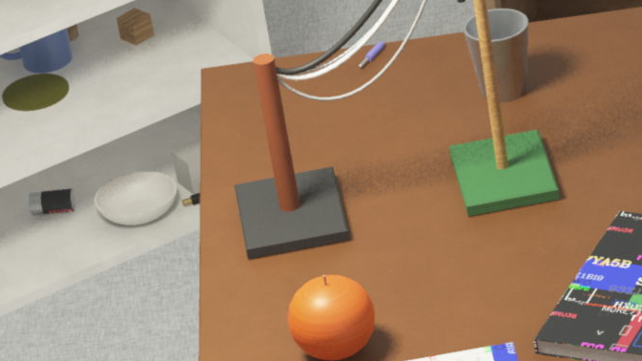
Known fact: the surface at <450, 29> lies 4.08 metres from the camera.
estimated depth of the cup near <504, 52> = 2.76 metres
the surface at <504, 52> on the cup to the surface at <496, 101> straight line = 0.12 metres
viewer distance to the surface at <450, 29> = 4.08 metres
